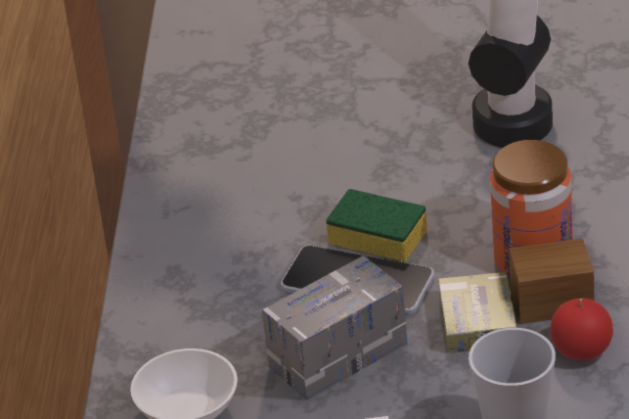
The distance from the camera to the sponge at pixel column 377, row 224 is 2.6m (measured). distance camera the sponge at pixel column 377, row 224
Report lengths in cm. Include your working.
Distance from the camera ≈ 260.0 cm (your figure)
Answer: 260.0 cm
